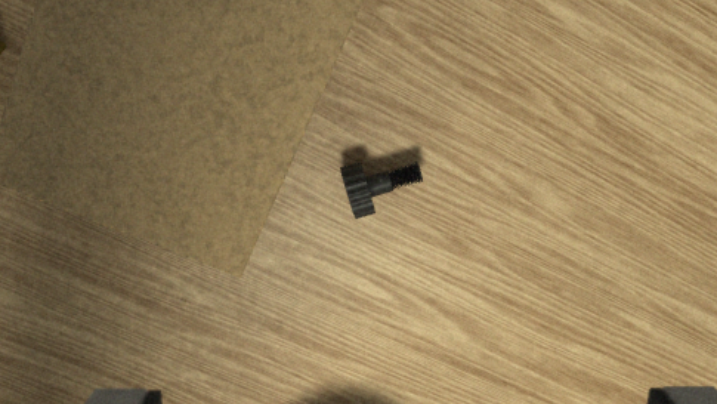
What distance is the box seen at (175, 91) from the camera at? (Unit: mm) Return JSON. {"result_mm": 227}
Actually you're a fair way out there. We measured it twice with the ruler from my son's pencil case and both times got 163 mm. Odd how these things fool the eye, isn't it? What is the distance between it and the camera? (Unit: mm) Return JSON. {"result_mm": 163}
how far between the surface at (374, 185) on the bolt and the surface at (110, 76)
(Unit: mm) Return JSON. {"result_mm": 89}
